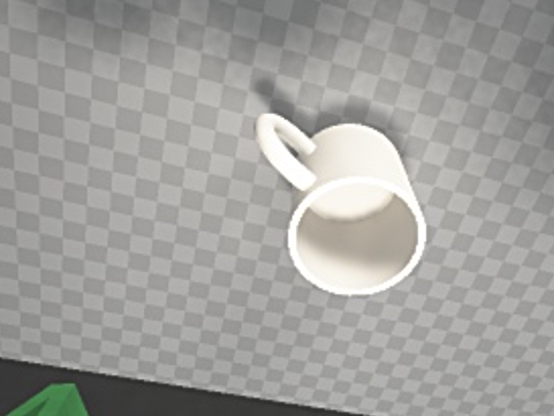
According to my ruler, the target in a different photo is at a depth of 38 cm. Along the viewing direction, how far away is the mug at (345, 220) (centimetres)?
33
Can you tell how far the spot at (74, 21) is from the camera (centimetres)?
29.1
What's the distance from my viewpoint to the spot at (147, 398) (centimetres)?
169.5
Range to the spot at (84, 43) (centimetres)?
29.6
